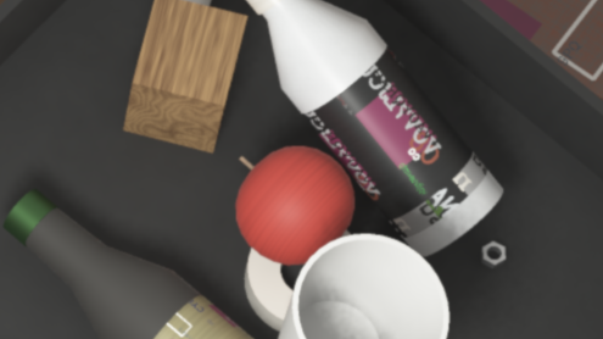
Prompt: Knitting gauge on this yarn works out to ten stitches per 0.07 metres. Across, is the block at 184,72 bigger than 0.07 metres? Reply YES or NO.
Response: NO

